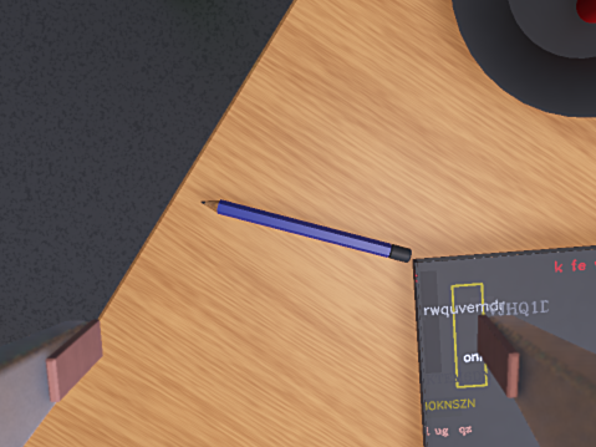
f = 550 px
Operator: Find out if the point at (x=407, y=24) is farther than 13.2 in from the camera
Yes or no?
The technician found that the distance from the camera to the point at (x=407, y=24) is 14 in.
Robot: Yes
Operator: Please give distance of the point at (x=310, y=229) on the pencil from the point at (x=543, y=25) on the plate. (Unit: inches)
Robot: 7.8
